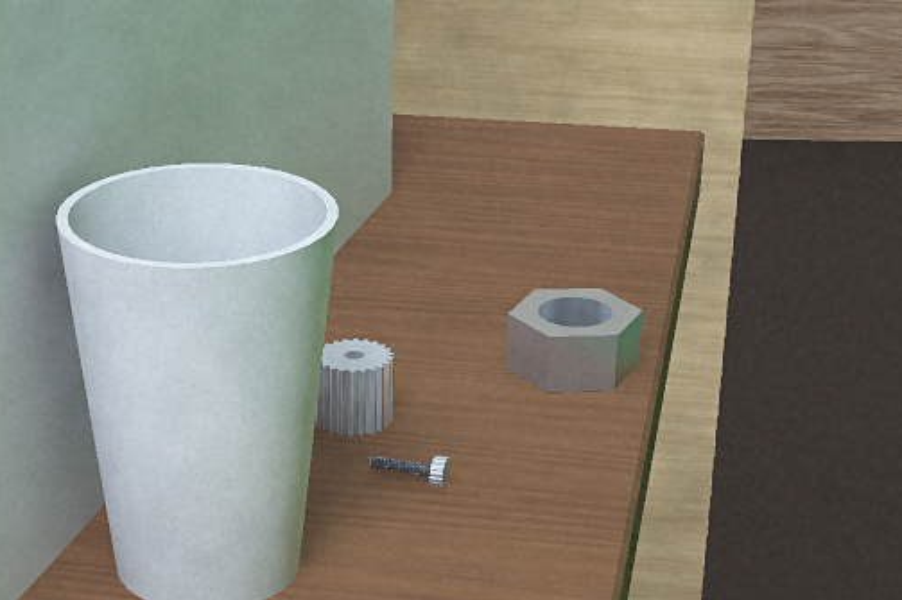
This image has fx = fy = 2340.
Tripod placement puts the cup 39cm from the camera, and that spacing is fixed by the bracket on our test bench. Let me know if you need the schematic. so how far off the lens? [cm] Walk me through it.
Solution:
Distance = 39.0 cm (your figure)
So the depth is 39.0 cm.
